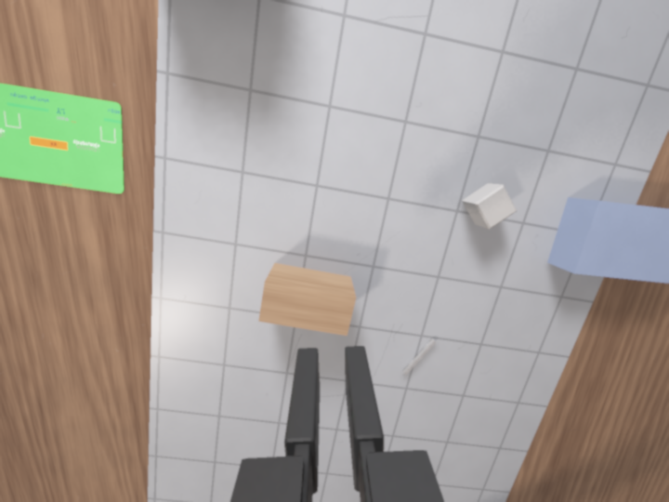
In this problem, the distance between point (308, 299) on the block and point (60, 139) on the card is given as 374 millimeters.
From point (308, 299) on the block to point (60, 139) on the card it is 374 millimeters.
